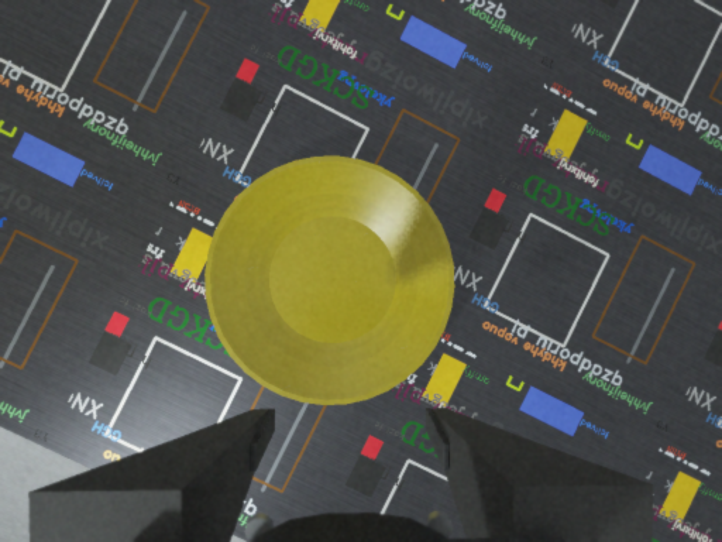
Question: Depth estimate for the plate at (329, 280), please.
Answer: About 20 centimetres

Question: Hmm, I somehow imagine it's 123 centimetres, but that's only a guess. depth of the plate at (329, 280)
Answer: About 20 centimetres

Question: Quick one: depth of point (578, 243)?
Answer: About 21 centimetres

